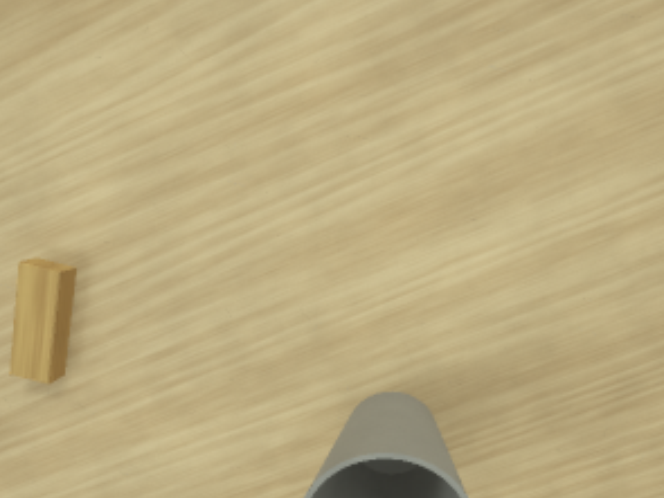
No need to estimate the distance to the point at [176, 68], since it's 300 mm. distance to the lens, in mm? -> 300 mm
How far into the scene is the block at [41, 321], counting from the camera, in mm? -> roughly 316 mm
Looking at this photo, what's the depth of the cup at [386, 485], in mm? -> roughly 301 mm
